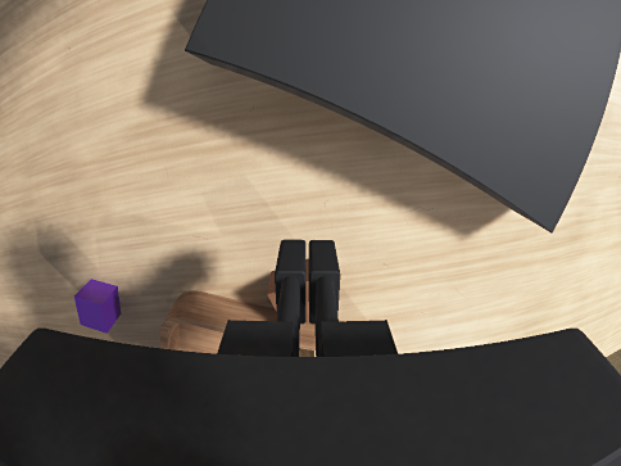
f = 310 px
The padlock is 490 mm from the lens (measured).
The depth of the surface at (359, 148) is 168 mm.
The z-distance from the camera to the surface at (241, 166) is 169 mm.
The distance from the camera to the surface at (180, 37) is 139 mm.
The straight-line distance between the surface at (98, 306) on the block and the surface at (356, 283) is 175 mm.
